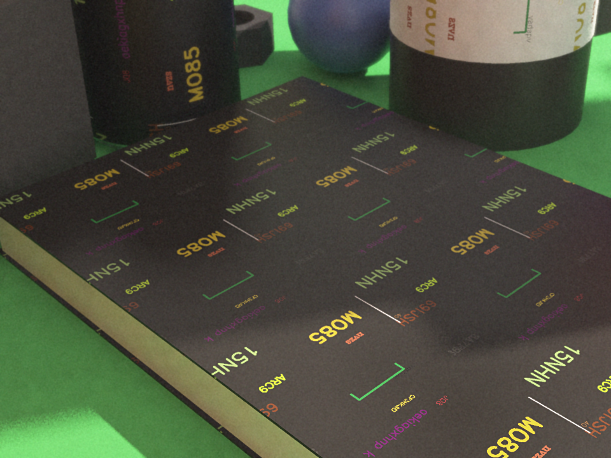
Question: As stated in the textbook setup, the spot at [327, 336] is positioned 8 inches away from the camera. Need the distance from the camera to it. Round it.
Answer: 8 inches.

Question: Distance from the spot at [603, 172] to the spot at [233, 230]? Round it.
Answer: 5 inches.

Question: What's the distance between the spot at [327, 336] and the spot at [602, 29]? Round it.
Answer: 10 inches.

